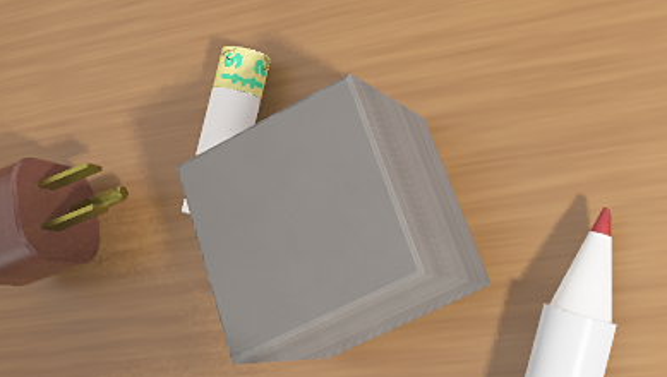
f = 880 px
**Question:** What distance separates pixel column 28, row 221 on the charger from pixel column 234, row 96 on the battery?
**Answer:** 0.067m

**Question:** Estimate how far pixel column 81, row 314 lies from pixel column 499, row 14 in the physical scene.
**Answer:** 0.157m

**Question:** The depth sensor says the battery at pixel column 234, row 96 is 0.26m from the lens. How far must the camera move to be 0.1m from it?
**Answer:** 0.16m

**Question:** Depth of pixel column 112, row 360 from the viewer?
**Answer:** 0.281m

